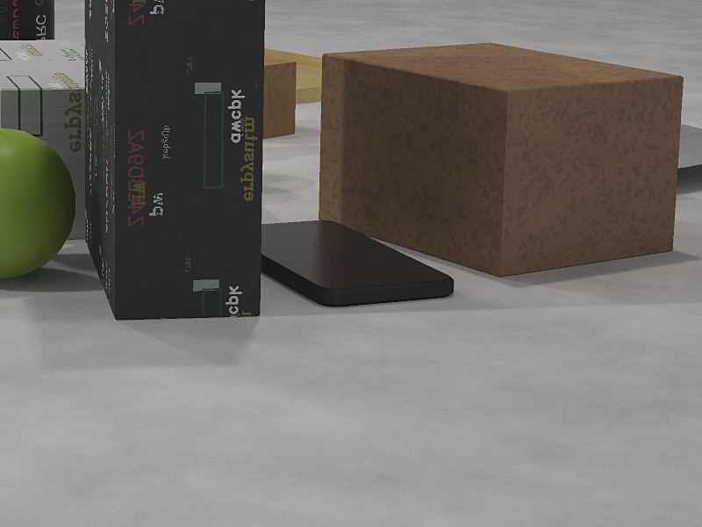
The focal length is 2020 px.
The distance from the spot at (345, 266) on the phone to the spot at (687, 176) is 362 mm.
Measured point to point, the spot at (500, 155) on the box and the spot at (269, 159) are 327 mm apart.
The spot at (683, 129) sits 1315 mm from the camera.
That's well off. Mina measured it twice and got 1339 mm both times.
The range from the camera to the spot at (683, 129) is 1339 mm.
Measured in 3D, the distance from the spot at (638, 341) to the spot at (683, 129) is 498 mm.
